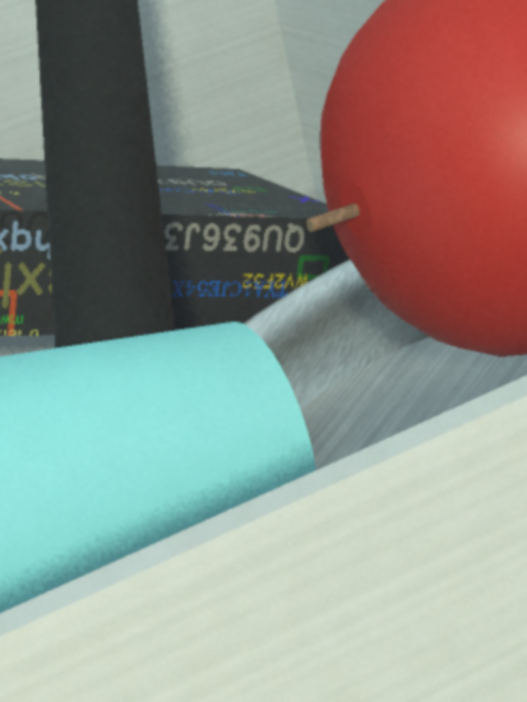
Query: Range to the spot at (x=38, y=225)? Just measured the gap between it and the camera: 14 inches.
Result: 14 inches
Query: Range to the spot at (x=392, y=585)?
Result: 6 inches
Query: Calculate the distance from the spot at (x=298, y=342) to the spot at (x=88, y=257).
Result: 3.1 inches
